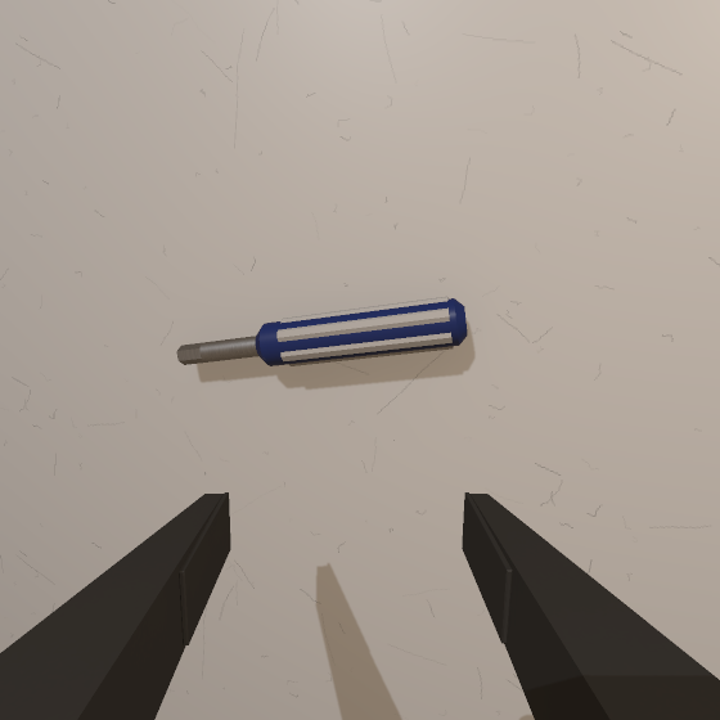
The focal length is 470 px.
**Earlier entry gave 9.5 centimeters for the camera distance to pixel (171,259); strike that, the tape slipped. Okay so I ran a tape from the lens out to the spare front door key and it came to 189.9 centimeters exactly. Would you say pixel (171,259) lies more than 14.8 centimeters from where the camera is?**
Yep.

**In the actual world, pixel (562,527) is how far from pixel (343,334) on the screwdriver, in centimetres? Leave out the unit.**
10.1

